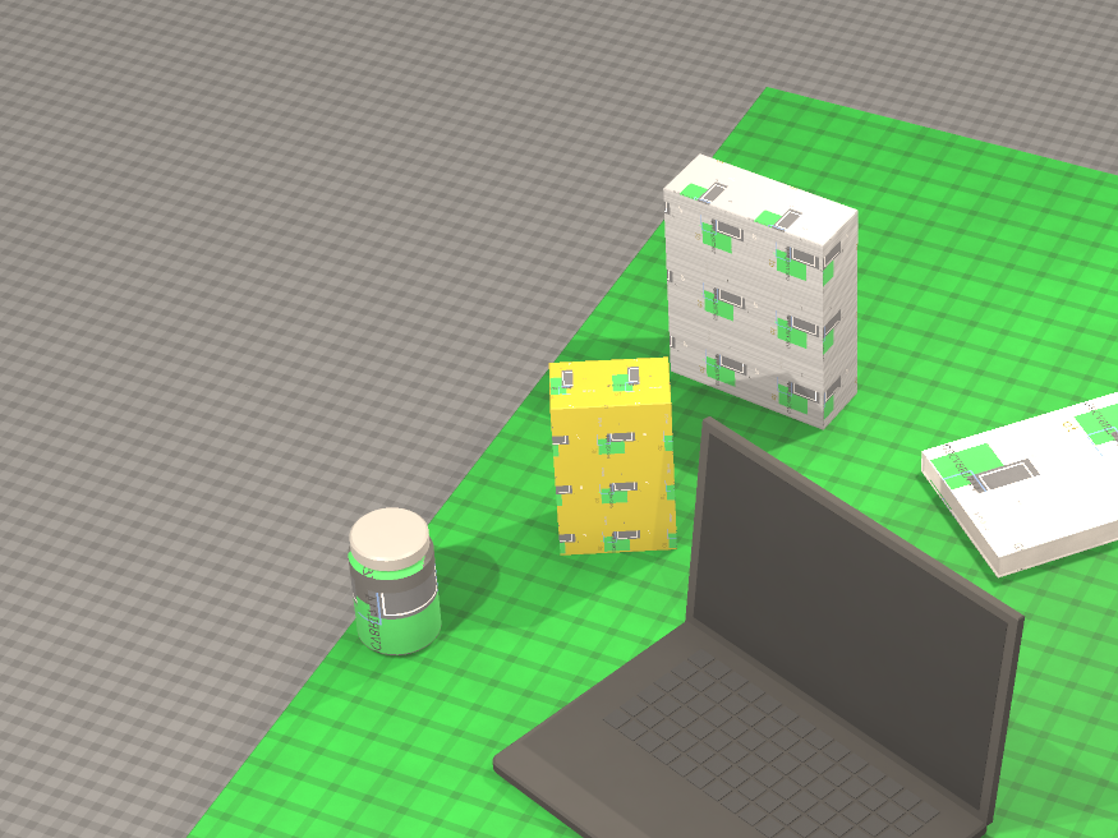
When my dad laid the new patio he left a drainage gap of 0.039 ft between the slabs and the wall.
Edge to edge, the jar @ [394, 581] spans 0.2 ft.
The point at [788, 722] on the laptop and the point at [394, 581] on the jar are 1.1 ft apart.
